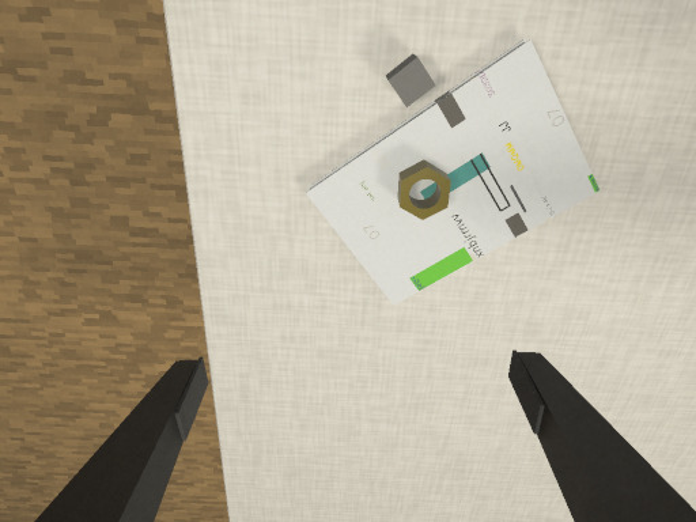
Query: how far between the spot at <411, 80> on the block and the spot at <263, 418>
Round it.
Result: 40 centimeters
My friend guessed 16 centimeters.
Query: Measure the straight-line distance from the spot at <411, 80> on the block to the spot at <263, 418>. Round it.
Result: 40 centimeters
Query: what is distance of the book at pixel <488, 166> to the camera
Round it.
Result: 37 centimeters
